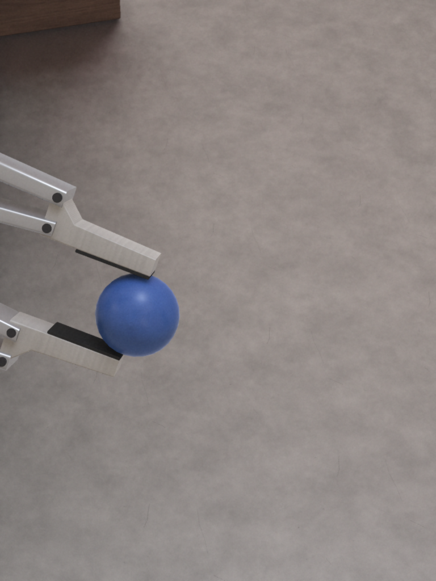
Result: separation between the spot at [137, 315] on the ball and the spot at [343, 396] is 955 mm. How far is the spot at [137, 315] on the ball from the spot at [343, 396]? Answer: The 3D distance between the spot at [137, 315] on the ball and the spot at [343, 396] comes to 955 mm.
